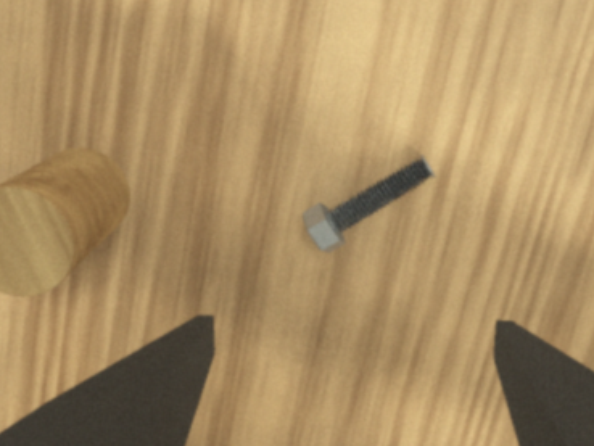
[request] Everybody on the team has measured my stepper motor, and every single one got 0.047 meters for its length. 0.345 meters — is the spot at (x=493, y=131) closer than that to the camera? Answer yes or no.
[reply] yes
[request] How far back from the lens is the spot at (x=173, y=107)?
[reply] 0.305 meters
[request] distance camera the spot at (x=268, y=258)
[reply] 0.323 meters
